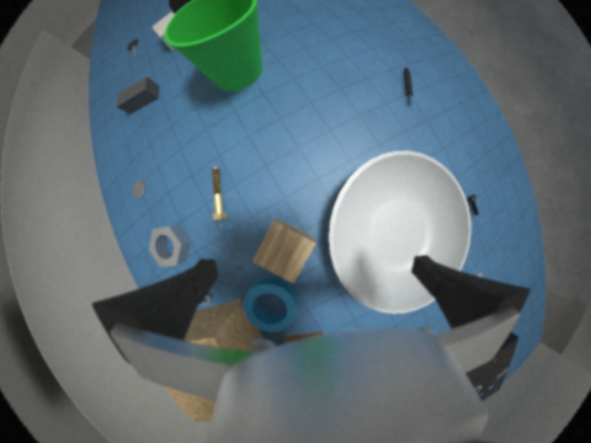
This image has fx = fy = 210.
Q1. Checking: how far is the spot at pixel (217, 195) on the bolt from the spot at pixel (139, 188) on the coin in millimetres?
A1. roughly 110 millimetres

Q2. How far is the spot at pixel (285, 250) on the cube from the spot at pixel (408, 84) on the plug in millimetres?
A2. roughly 212 millimetres

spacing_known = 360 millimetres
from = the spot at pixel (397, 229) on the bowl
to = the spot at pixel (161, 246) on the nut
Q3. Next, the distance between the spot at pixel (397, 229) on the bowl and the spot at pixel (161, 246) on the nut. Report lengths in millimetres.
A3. 360 millimetres

